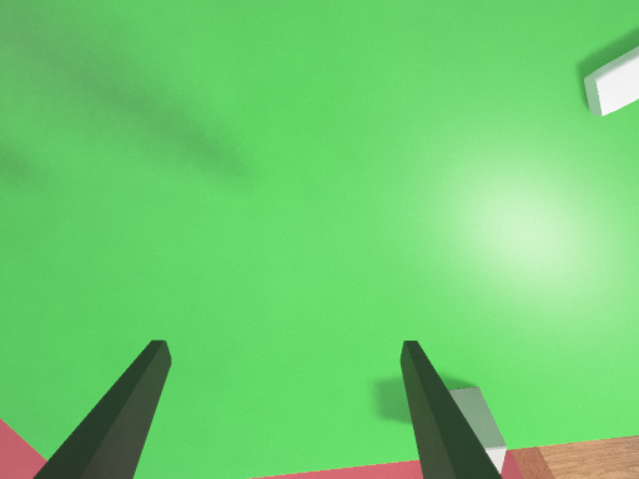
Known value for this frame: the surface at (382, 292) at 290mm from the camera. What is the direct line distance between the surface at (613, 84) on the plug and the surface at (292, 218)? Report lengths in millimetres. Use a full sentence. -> From the surface at (613, 84) on the plug to the surface at (292, 218) it is 209mm.
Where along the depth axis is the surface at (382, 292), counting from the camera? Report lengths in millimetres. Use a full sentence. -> Seen from the camera, the surface at (382, 292) lies at a depth of 290mm.
